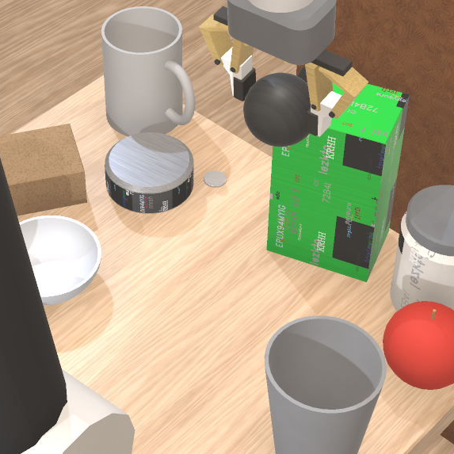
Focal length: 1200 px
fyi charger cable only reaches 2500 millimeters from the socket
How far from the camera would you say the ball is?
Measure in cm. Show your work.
True size ≈ 4.9 cm
Edge pixels: (243, 109), (309, 109)
Apparent size = 309 − 243 = 66 px
Depth = focal length × true size / apparent size = 1200 × 4.9 / 66 = 89.1 cm
